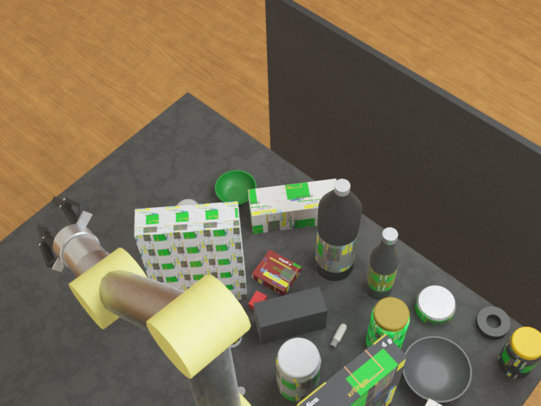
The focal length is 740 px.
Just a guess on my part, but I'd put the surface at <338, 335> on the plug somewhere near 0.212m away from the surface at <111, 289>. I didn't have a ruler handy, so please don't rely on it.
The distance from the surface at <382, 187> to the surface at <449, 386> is 0.846m.
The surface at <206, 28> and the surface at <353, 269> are 1.944m apart.
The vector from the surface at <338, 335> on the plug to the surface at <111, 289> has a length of 0.601m.
